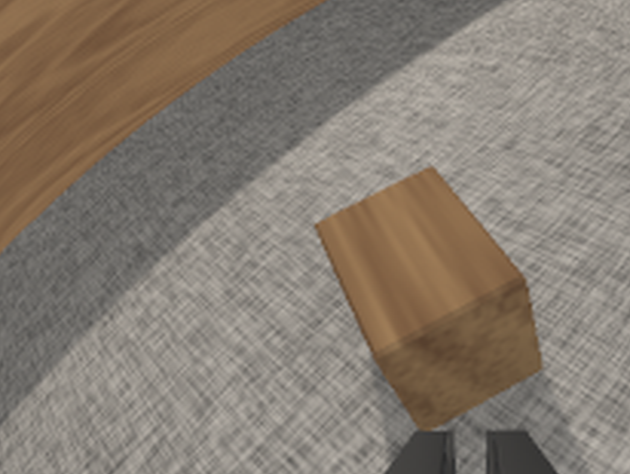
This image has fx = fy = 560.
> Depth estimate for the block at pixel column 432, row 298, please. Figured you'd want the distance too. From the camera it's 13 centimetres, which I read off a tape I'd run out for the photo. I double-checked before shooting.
13 centimetres
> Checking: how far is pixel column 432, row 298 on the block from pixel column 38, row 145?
About 71 centimetres
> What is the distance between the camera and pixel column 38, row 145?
About 69 centimetres
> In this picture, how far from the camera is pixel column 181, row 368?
About 21 centimetres
